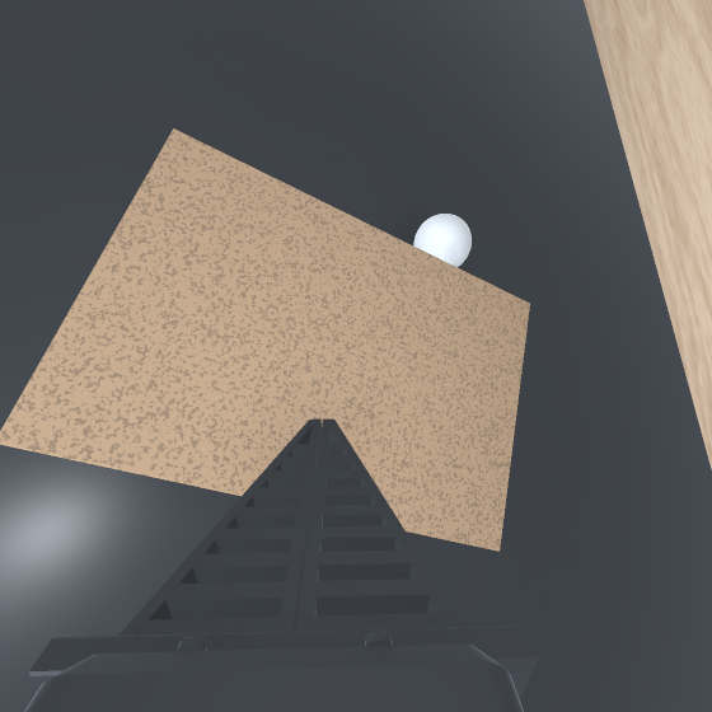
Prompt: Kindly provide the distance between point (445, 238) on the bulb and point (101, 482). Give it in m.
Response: 0.284

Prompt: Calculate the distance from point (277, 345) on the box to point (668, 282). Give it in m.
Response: 0.558

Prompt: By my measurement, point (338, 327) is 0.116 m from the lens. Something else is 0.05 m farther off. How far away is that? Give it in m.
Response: 0.166

